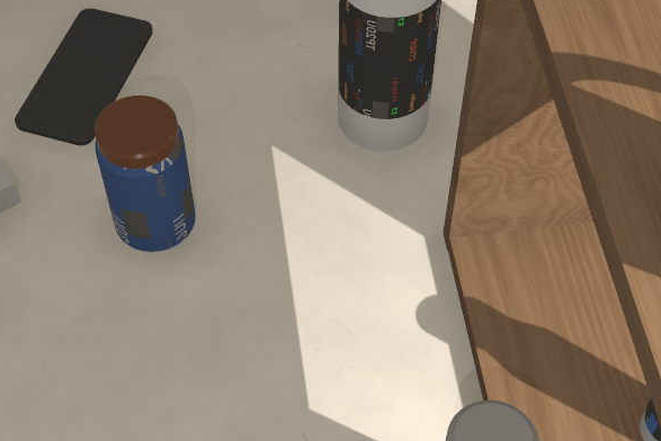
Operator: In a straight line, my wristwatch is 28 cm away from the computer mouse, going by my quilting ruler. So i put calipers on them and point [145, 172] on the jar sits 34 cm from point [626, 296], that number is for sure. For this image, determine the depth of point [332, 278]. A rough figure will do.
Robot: The camera is 73 cm from point [332, 278].
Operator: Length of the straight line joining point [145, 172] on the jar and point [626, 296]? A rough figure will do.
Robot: 34 cm, going by the figure you gave.
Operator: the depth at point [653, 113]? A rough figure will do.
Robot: It's 45 cm away.
